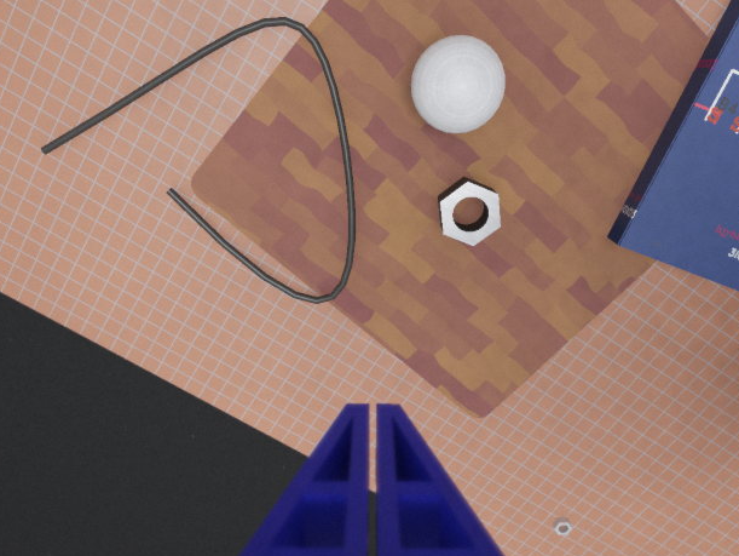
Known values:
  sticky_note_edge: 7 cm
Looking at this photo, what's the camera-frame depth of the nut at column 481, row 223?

The camera is 41.2 cm from the nut at column 481, row 223.

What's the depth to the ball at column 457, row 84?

I'd say 34.1 cm.

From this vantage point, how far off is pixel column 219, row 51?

39.1 cm from the camera.

